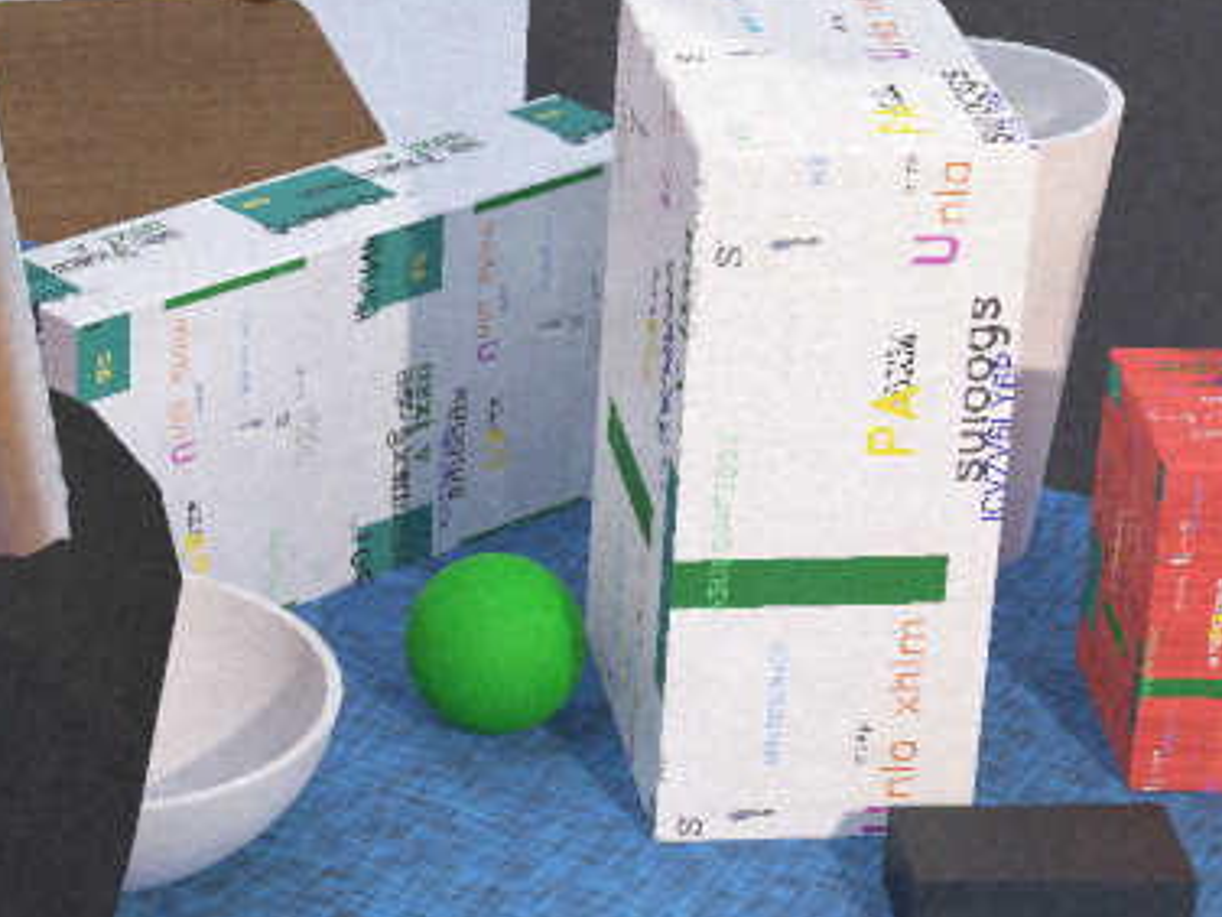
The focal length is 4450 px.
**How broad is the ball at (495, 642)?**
The ball at (495, 642) has a width of 39 mm.

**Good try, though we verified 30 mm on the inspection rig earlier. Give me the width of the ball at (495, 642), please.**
The ball at (495, 642) has a width of 30 mm.

